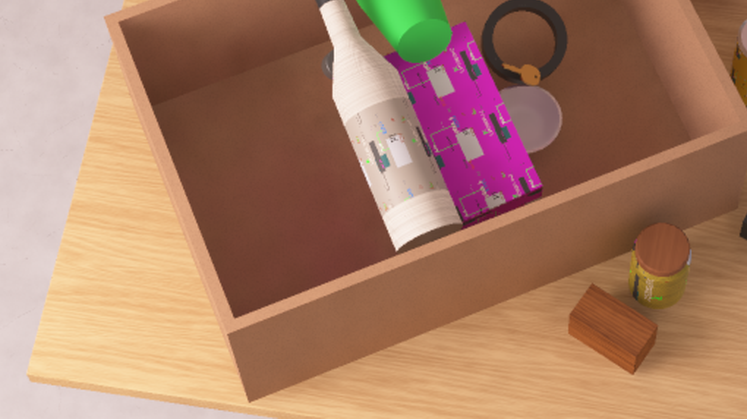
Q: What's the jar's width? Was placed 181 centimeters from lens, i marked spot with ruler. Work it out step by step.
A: Depth = 181.0 cm (as stated)
Edge pixels: (632, 262), (688, 269)
Span in the image = sqrt((688 - 632)^2 + (269 - 262)^2) = 56 px
Focal length ≈ 2250 px
Physical span = depth * span in the image / focal length = 181.0 * 56 / 2250 = 4.5 cm
